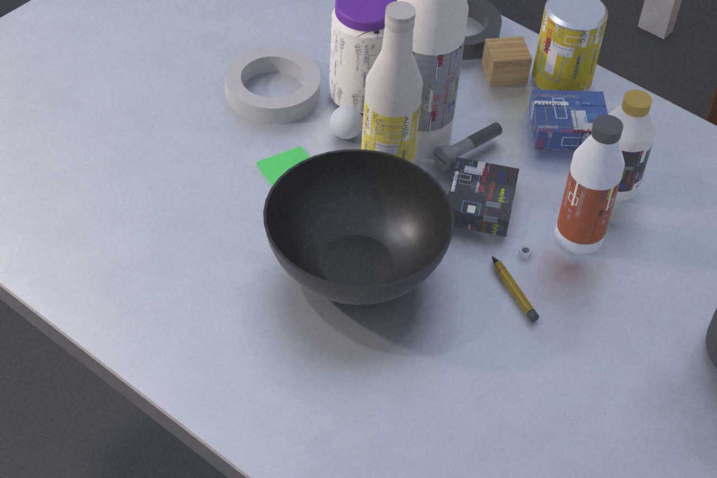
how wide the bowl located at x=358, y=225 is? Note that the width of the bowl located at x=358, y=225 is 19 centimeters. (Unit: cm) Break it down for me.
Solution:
Real span = 19.0 cm (given)
There's nothing to calculate: the width is 19.0 cm.
